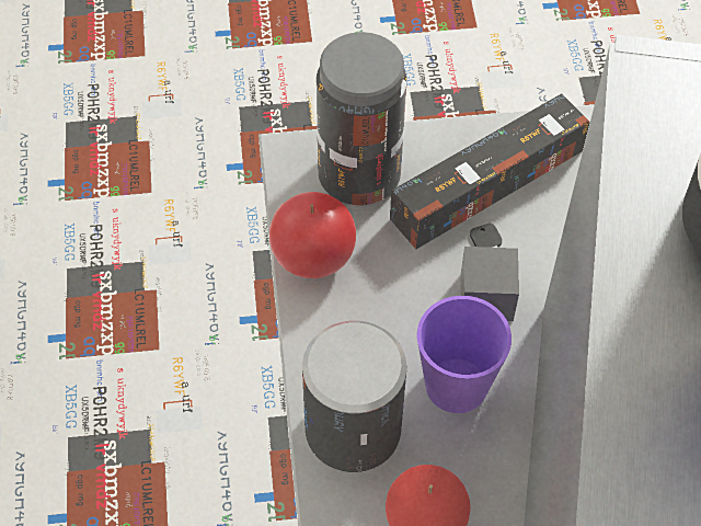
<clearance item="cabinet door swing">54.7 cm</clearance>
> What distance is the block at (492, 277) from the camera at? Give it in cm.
109.1 cm
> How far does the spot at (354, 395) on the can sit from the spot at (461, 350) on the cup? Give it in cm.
15.5 cm
